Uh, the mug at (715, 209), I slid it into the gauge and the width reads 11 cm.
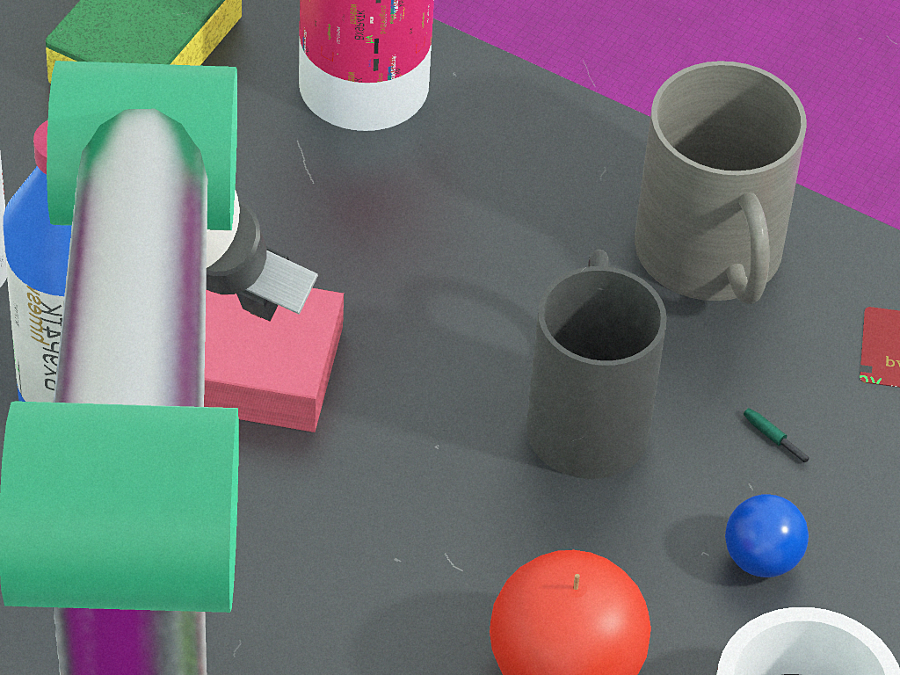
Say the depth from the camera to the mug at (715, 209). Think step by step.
Actual size ~ 11.0 cm, as given
Edge pixels: (643, 166), (792, 194)
Size in pixels = sqrt((792 - 643)**2 + (194 - 166)**2) = 152 px
Focal length ~ 3310 px
Depth = focal length * actual size / size in pixels = 3310 * 11.0 / 152 = 239.5 cm
